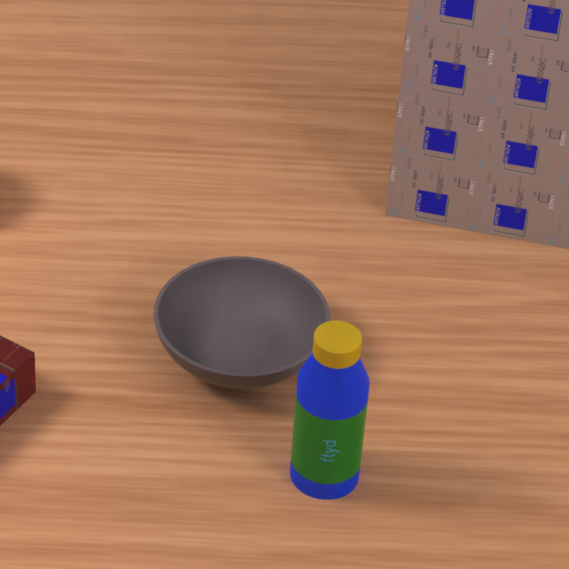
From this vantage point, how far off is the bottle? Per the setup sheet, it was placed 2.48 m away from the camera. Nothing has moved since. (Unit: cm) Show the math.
Distance from the camera = 248.0 cm (your figure)
There's nothing to calculate: the depth is 248.0 cm.
